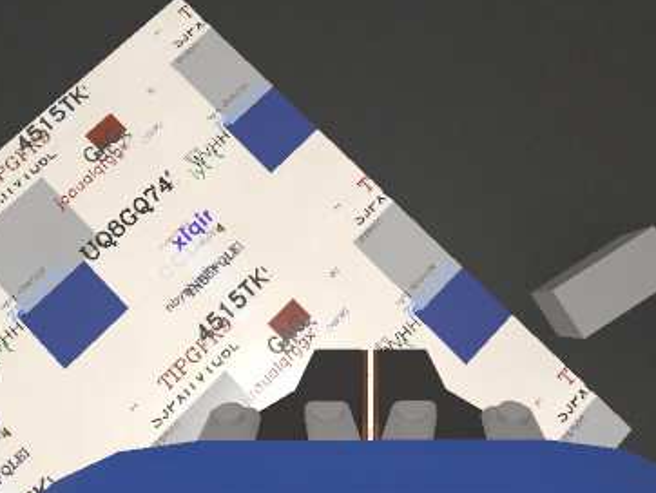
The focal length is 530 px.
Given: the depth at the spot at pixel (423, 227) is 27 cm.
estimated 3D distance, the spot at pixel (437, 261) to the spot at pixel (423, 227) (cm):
1.9
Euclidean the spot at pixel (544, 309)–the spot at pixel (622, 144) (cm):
10
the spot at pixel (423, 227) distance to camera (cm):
27
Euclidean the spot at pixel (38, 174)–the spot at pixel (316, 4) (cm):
17.3
